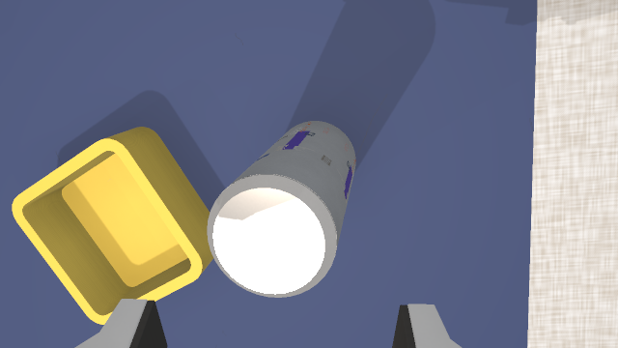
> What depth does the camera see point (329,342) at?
34.3 centimetres
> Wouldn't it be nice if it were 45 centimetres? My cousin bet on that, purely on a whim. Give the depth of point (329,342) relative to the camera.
34.3 centimetres
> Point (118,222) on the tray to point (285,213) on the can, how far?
21.4 centimetres
